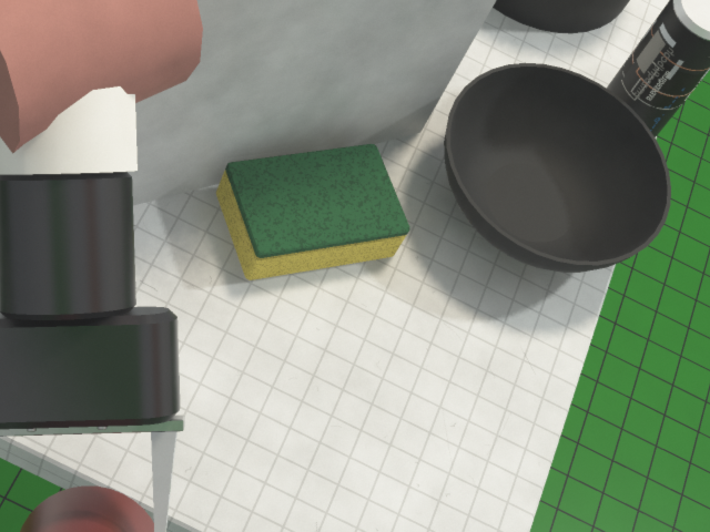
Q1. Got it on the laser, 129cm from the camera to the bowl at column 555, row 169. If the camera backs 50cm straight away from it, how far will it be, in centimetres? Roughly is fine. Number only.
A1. 179

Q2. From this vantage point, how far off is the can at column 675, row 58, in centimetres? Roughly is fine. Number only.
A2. 124

